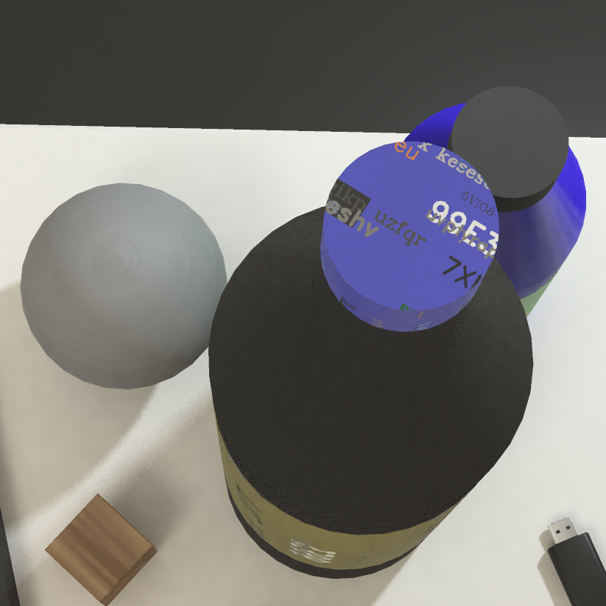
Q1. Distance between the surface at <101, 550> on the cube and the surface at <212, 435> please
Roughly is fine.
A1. Around 2 in.

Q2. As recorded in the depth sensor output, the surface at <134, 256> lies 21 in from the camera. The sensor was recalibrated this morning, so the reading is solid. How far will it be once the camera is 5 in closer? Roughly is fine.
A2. Going by the figure you gave, it's 16 in.

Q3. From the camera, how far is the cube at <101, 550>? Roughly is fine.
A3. The camera is 22 in from the cube at <101, 550>.

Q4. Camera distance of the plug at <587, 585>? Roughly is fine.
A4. 23 in.

